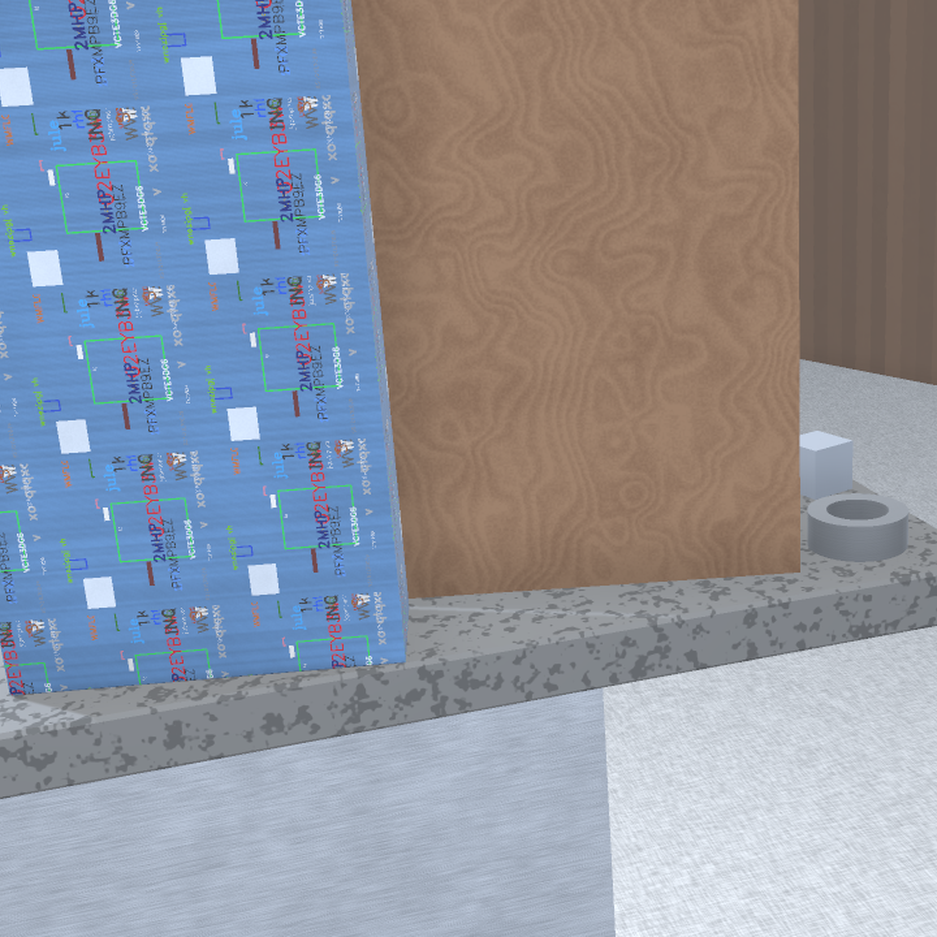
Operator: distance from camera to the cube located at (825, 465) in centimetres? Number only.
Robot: 79
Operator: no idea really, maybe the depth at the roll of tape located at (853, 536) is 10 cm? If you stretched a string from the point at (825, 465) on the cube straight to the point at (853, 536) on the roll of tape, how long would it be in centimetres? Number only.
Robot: 10
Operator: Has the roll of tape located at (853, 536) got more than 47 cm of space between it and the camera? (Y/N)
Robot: Y
